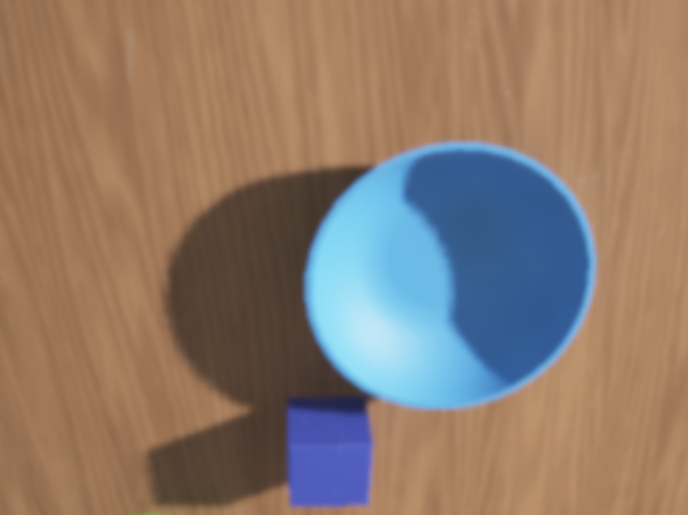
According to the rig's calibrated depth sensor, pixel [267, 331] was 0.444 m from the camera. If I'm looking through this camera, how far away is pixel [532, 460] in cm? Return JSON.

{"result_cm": 50.1}

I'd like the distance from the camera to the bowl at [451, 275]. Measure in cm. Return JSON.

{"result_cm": 43.1}

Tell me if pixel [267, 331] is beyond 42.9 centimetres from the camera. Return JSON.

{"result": true}

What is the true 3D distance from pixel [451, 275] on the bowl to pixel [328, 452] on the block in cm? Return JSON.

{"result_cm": 12.5}

